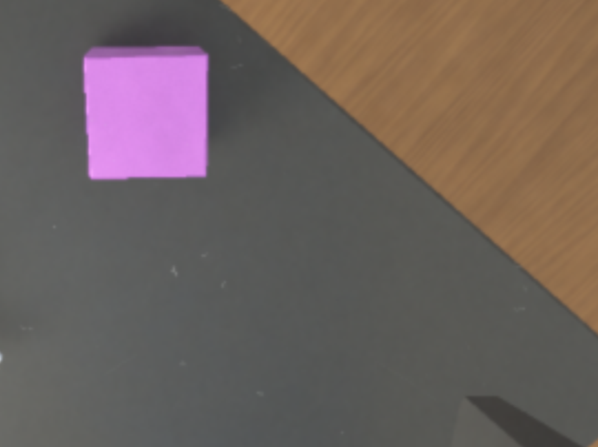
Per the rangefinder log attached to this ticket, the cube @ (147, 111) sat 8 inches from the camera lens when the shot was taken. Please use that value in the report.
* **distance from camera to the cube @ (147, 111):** 8 inches
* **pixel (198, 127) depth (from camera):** 8.2 inches
